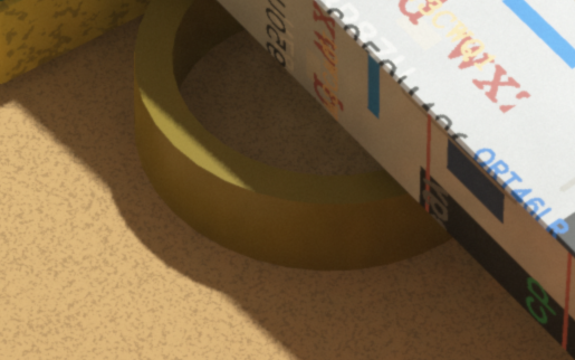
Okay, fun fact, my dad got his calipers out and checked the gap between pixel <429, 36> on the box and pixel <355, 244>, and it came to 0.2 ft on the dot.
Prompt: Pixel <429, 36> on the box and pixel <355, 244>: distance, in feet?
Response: 0.2 ft

